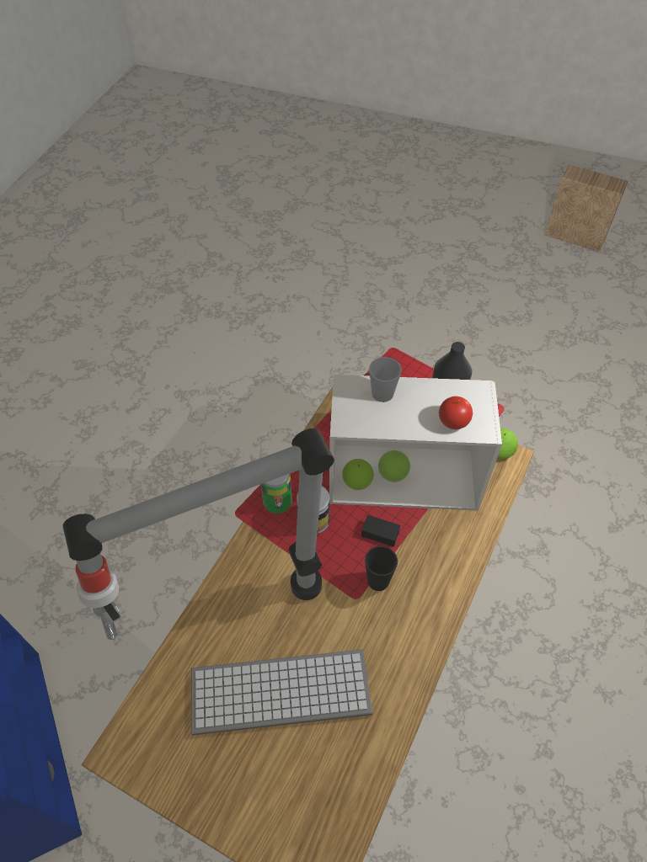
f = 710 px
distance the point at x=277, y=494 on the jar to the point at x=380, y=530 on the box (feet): 0.8
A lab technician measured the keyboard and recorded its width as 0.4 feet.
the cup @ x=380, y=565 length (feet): 0.3
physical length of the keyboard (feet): 1.1
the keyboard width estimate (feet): 0.4
